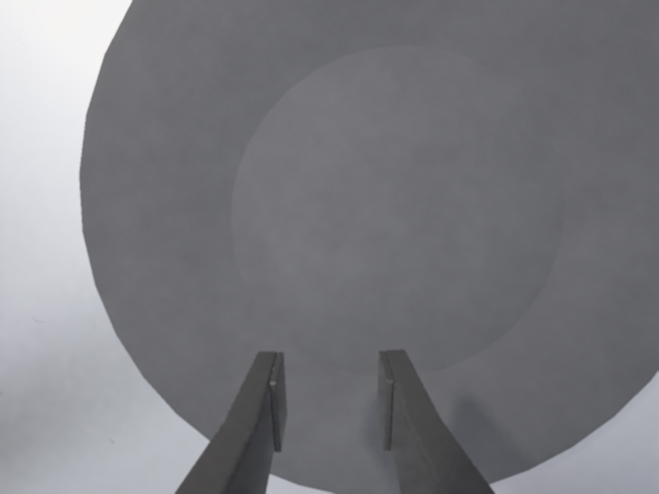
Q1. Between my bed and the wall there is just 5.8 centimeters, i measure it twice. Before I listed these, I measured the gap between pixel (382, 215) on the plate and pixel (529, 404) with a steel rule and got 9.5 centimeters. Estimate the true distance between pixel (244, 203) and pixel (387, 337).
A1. 7.6 centimeters

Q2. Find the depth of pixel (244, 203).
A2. That's 11.7 centimeters.

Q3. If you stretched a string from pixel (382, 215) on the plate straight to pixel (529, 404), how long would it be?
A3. Straight line: 9.5 centimeters.

